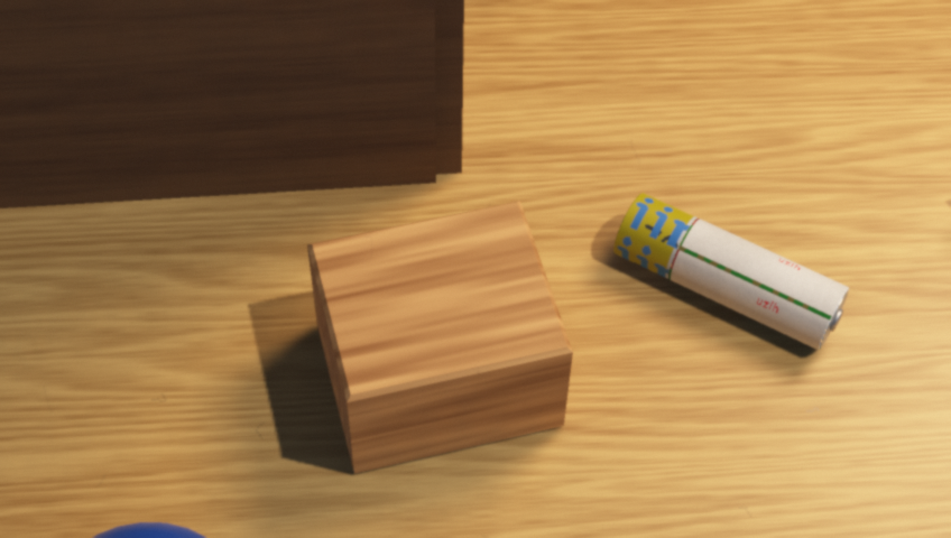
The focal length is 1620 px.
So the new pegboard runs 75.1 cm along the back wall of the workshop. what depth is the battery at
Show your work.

Physical size ≈ 2.0 cm
Endpoints: (716, 301), (745, 240)
Apparent size = √((745 − 716)² + (301 − 240)²) = 68 px
Depth = focal length × physical size ÷ apparent size = 1620 × 2.0 ÷ 68 = 47.6 cm
